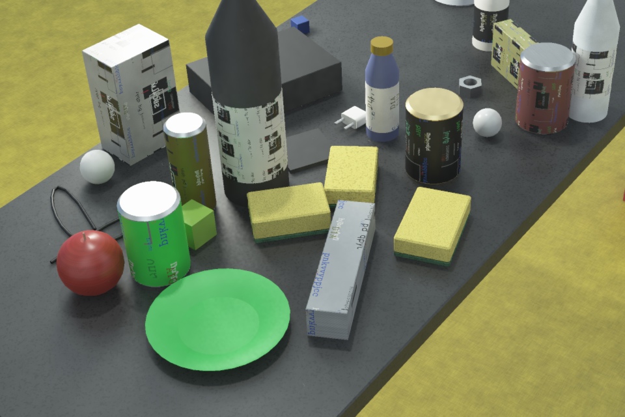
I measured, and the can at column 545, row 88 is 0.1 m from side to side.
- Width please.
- 0.1 m
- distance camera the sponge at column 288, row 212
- 1.85 m
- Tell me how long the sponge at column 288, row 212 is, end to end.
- 0.14 m
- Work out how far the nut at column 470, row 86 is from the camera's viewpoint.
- 2.19 m
